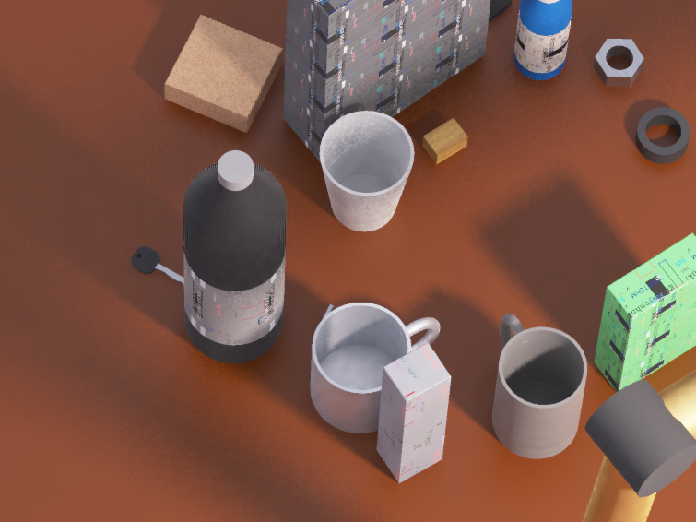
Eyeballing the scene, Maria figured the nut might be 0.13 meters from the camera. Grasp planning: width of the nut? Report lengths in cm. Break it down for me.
Depth: about 469.2 cm
Endpoints: (595, 62), (642, 62)
Span in the image = 642 - 595 = 47 px
Focal length: about 5190 px
Actual span = depth * span in the image / focal length = 469.2 * 47 / 5190 = 4.2 cm
